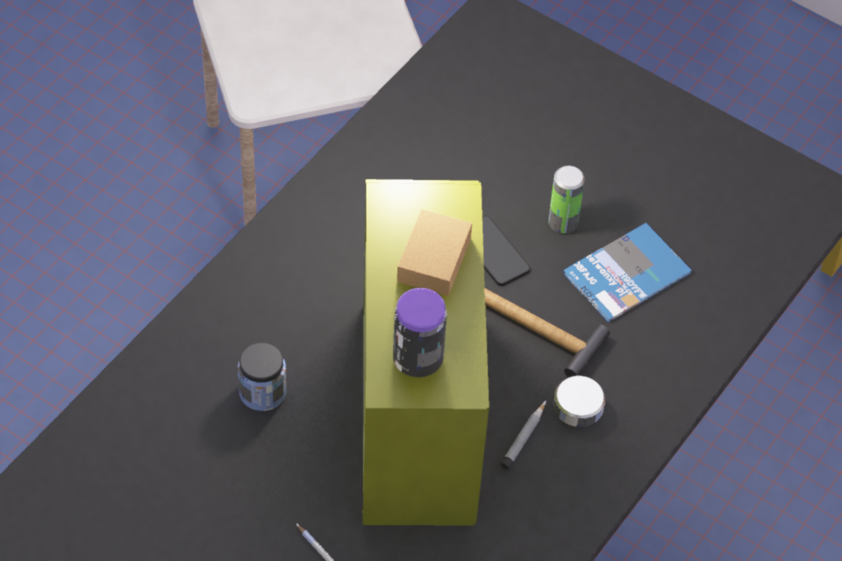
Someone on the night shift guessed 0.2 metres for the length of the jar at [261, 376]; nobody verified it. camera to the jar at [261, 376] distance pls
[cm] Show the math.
Real size ≈ 11.6 cm
Edge pixels: (261, 343), (261, 410)
Size in the image = 410 - 343 = 67 px
Focal length ≈ 2160 px
Depth = focal length * real size / size in the image = 2160 * 11.6 / 67 = 374.0 cm
